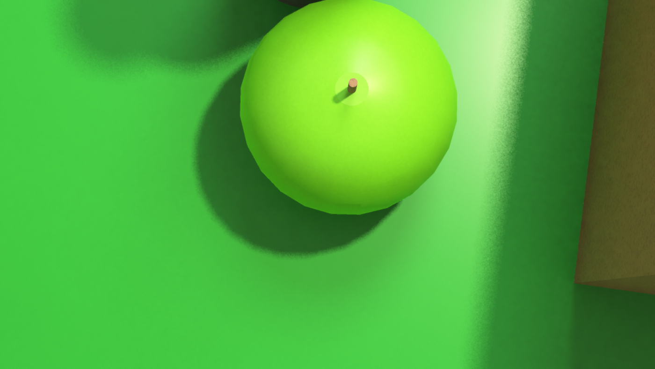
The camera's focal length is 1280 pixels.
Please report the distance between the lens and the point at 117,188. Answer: 42 cm.
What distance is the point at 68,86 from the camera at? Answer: 42 cm.
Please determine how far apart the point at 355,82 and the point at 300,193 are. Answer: 4 cm.
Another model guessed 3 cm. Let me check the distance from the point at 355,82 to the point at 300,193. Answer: 4 cm.
